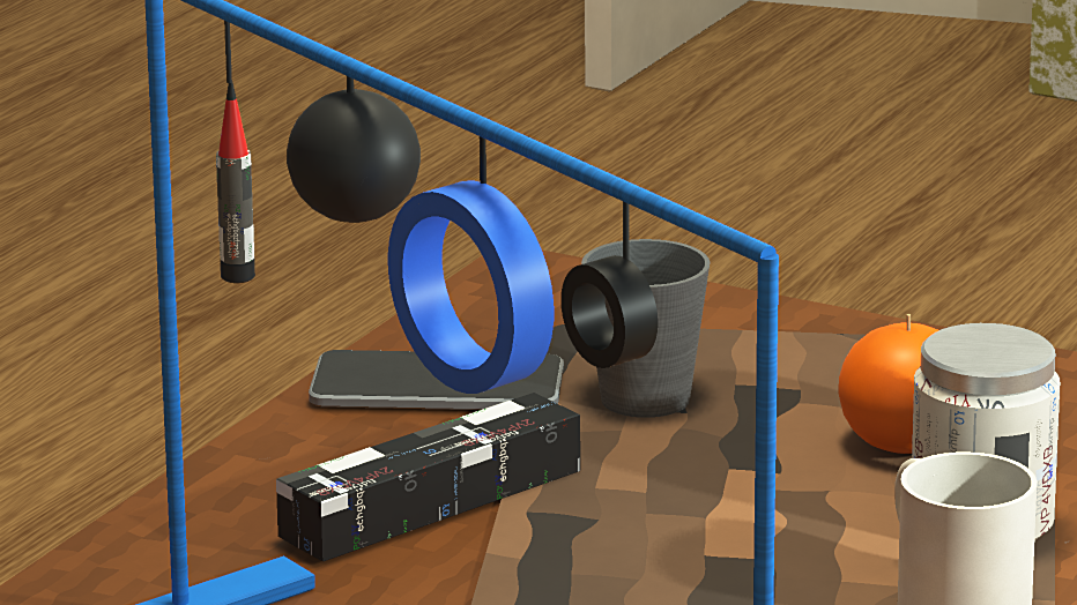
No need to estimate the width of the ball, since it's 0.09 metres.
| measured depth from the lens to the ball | 2.84 metres |
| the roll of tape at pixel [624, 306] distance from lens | 2.64 metres |
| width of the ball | 0.09 metres |
